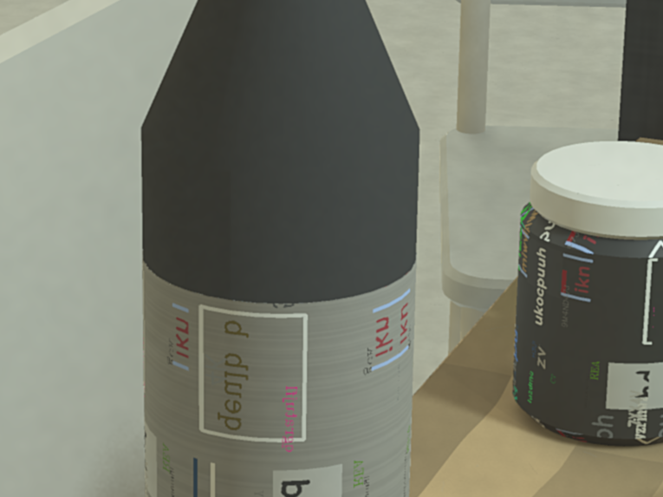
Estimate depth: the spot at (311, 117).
Around 616 mm
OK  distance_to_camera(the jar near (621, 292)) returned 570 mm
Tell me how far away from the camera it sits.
570 mm
